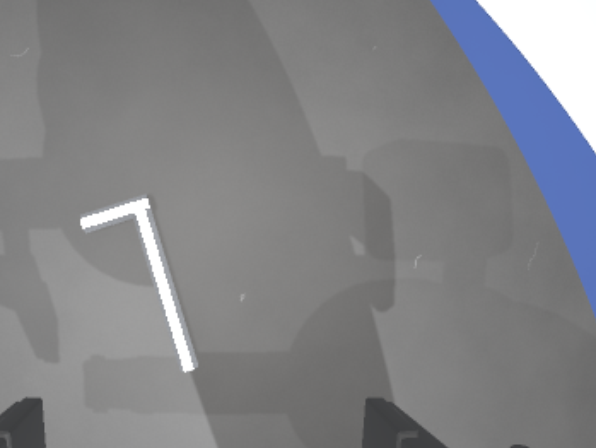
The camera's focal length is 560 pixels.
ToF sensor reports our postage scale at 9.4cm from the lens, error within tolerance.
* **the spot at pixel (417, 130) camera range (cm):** 19
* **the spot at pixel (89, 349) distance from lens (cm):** 17
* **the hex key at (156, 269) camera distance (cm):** 17
